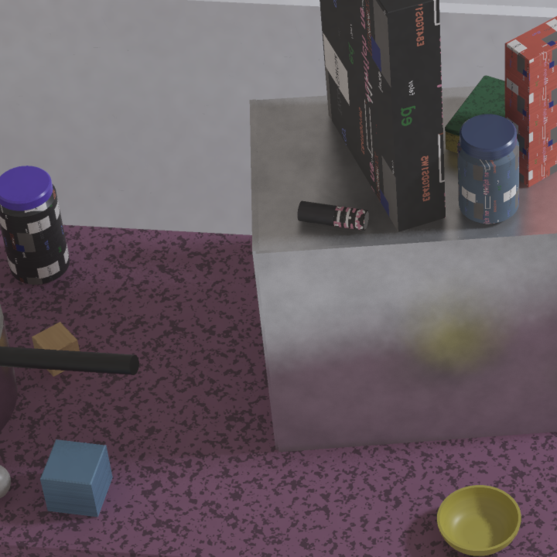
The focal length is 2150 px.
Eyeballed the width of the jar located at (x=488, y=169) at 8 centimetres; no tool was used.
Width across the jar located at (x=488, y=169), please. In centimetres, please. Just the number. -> 6
